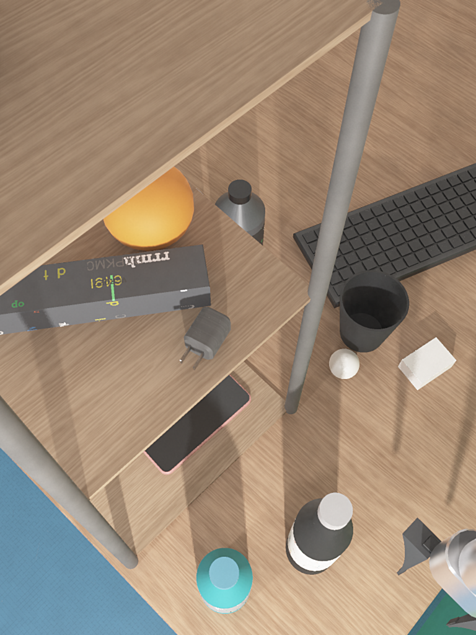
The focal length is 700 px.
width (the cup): 8.6 cm
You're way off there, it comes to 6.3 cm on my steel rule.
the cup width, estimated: 6.3 cm
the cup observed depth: 70.6 cm
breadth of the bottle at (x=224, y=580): 4.2 cm
